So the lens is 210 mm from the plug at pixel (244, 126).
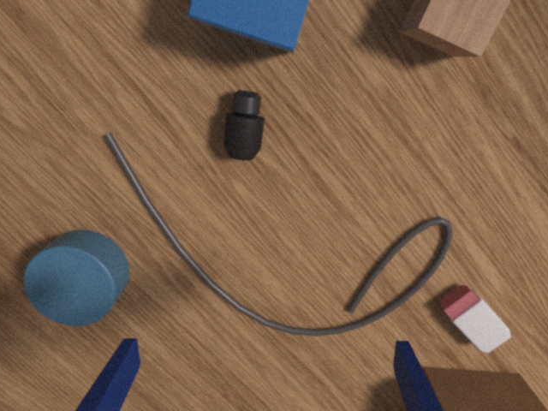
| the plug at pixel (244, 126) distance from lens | 210 mm |
